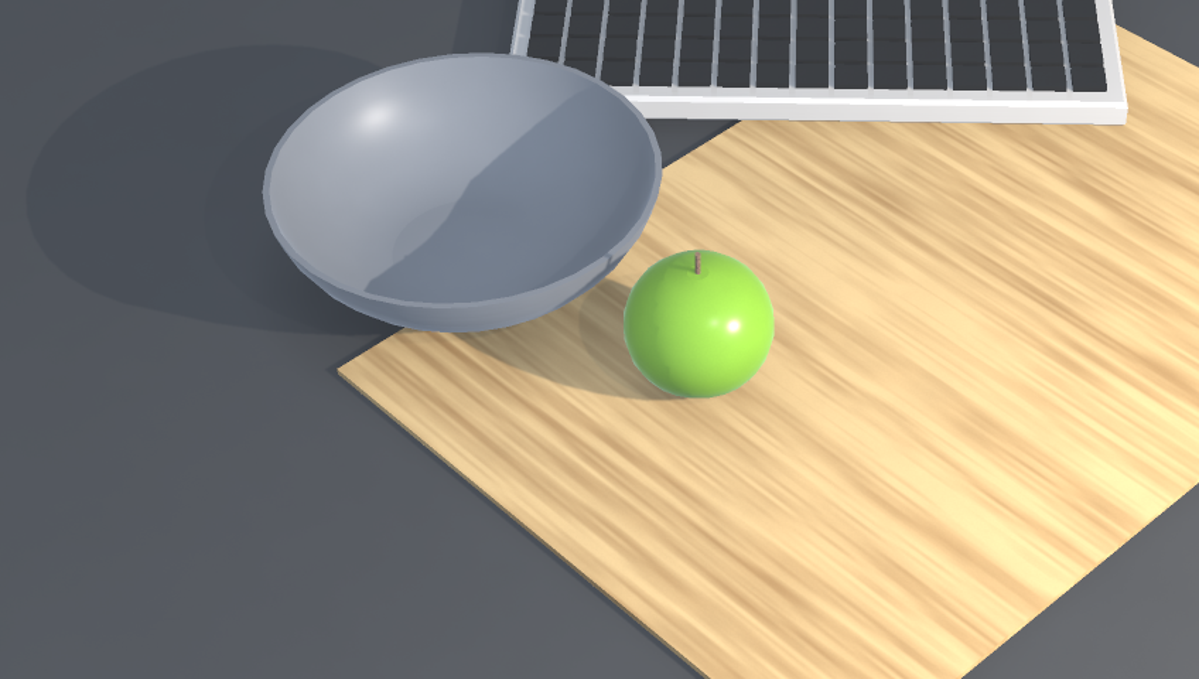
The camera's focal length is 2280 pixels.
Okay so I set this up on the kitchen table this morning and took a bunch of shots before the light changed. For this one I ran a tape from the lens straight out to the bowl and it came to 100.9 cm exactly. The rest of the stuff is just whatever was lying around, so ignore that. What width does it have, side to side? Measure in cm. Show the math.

Distance ≈ 100.9 cm (given)
Opposite edges: (263, 192), (658, 192)
Apparent size = 658 - 263 = 395 px
Actual size = distance * apparent size / focal length = 100.9 * 395 / 2280 = 17.5 cm
